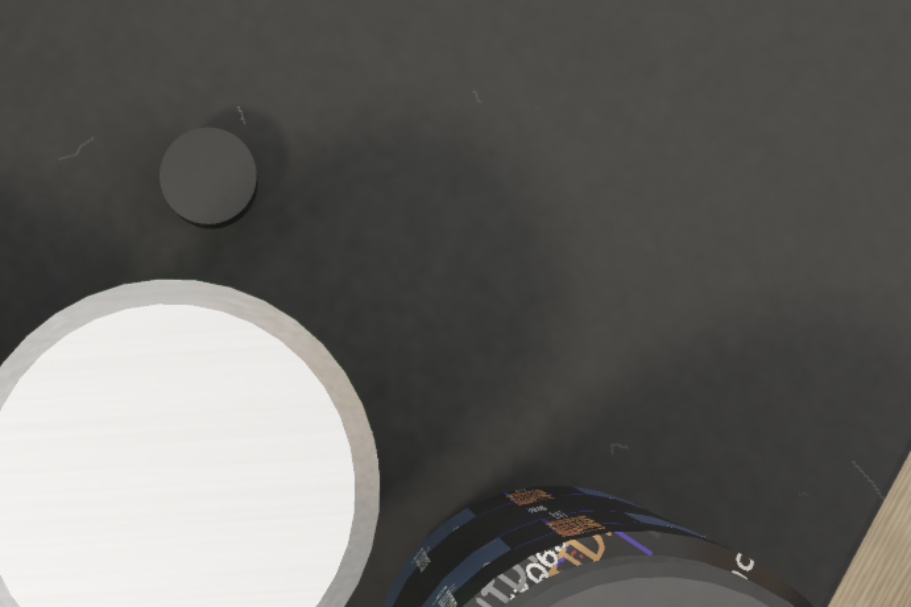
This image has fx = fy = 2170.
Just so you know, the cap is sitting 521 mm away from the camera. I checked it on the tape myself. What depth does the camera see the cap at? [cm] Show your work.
Distance from the camera = 52.1 cm (your figure)
No estimate is needed, so the answer is 52.1 cm.
